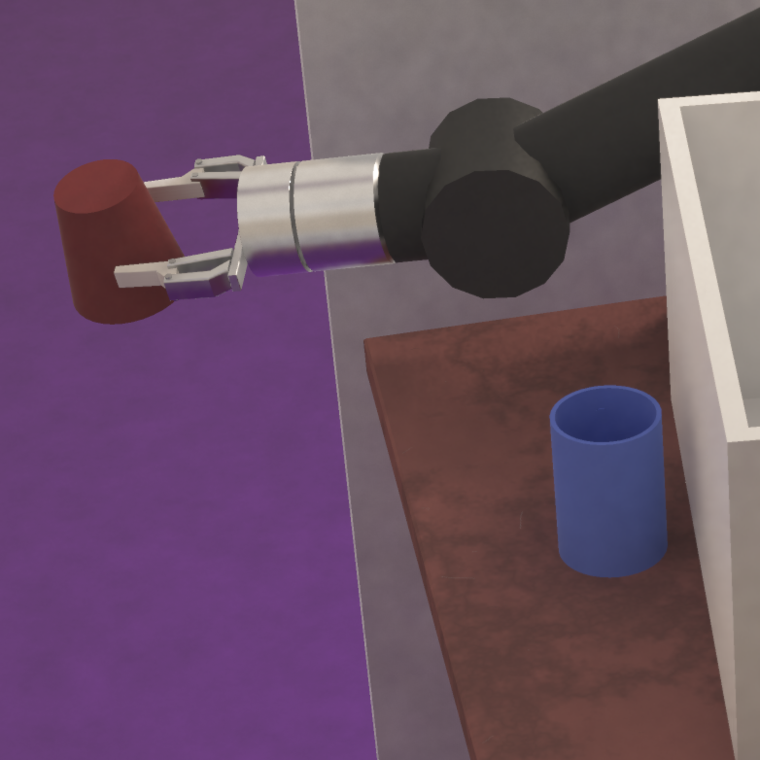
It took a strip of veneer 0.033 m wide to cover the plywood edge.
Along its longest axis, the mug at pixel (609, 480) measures 0.12 m.
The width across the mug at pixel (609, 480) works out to 0.07 m.
